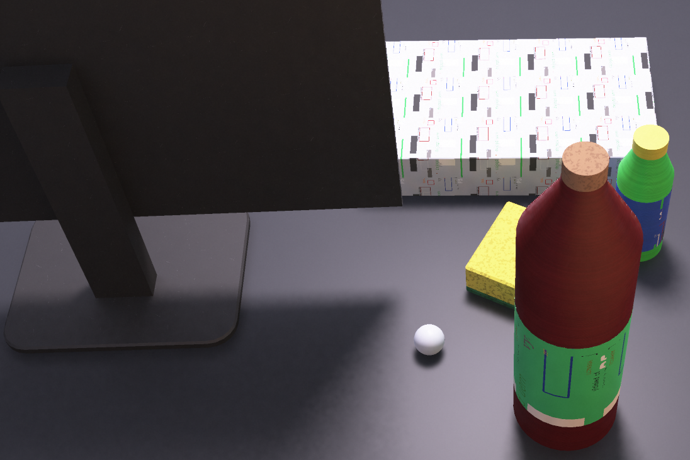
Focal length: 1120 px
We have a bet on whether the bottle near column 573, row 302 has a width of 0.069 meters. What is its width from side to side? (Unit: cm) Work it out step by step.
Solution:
Distance from the camera: about 80.2 cm
Edge pixels: (515, 286), (633, 305)
Span in the image = sqrt((633 - 515)^2 + (305 - 286)^2) = 120 px
Physical span = distance from the camera * span in the image / focal length = 80.2 * 120 / 1120 = 8.6 cm
